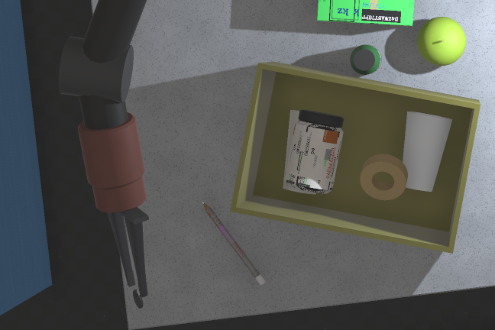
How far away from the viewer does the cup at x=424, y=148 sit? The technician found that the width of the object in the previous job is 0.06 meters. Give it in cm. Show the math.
Real size ~ 5.4 cm
Endpoints: (404, 148), (442, 155)
Size in pixels = sqrt((442 - 404)**2 + (155 - 148)**2) = 39 px
Focal length ~ 2010 px
Depth = focal length * real size / size in pixels = 2010 * 5.4 / 39 = 278.3 cm
